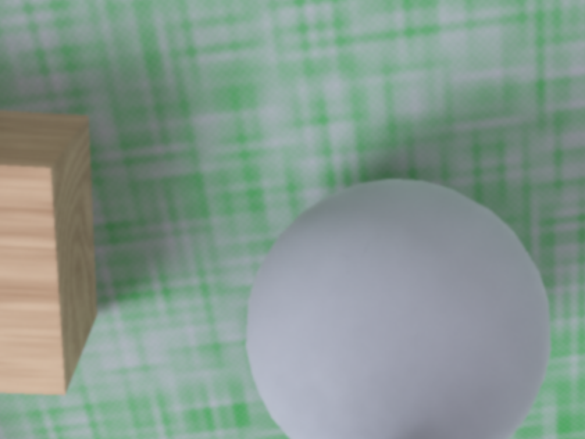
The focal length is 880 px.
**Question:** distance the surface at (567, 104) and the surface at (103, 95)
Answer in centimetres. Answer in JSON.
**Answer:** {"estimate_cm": 9.3}

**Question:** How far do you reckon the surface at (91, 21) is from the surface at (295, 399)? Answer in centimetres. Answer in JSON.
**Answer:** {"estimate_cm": 8.2}

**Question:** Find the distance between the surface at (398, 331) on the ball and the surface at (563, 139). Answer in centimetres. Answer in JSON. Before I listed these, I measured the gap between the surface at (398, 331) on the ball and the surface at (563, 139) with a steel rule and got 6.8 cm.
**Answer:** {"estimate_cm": 6.8}

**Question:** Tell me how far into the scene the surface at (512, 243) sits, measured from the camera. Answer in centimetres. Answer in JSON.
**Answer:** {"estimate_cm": 15.3}

